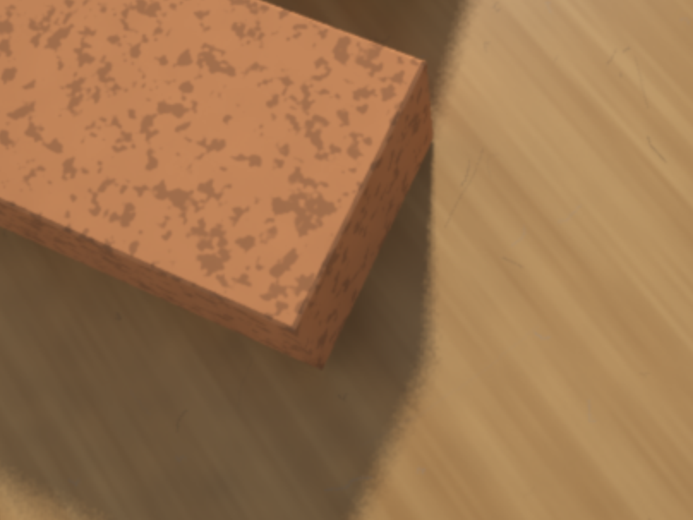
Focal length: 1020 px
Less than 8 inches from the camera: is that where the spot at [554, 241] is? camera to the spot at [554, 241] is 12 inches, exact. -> no
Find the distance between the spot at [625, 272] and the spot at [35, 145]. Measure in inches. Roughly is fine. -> 7 inches
